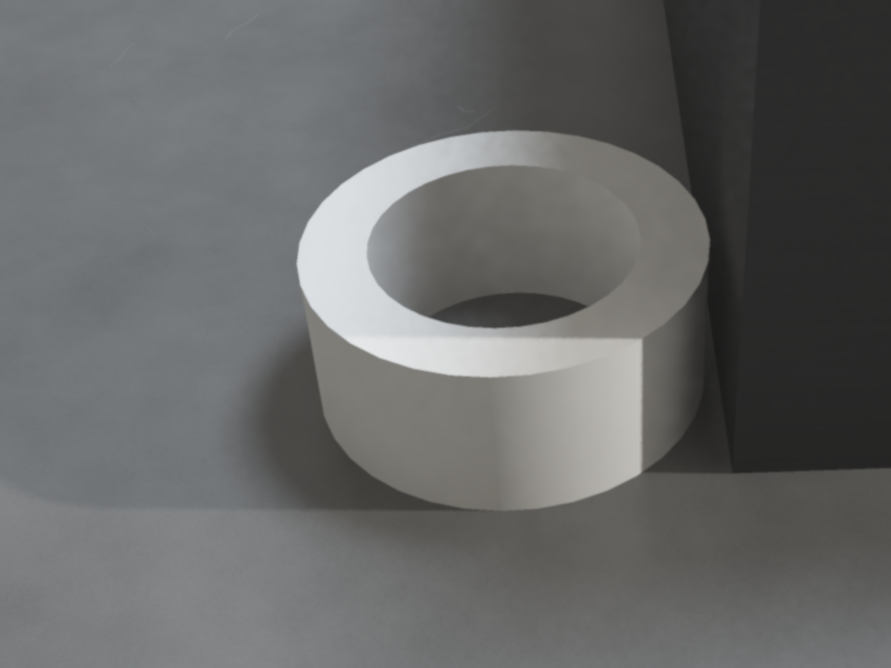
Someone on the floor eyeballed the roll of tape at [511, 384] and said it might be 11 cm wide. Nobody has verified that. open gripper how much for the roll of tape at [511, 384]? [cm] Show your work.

Distance from the camera: about 40.7 cm
Endpoints: (313, 354), (707, 286)
Apparent size = sqrt((707 - 313)^2 + (354 - 286)^2) = 400 px
Focal length: about 1520 px
True size = distance from the camera * apparent size / focal length = 40.7 * 400 / 1520 = 10.7 cm
